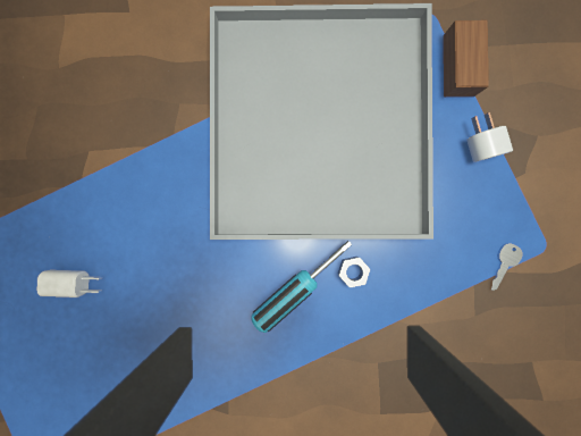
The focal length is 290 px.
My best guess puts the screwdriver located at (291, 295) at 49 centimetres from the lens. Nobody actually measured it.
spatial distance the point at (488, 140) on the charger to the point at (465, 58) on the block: 8 centimetres
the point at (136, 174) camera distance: 30 centimetres
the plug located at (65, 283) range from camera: 27 centimetres
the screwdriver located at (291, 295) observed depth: 27 centimetres
